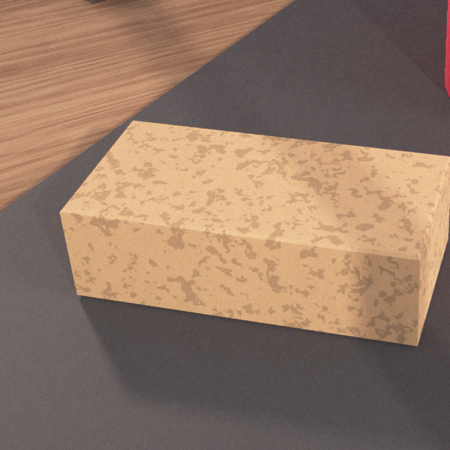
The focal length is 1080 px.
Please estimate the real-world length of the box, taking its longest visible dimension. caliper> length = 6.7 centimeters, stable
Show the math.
True span = 6.7 cm (as stated)
So the length is 6.7 cm.
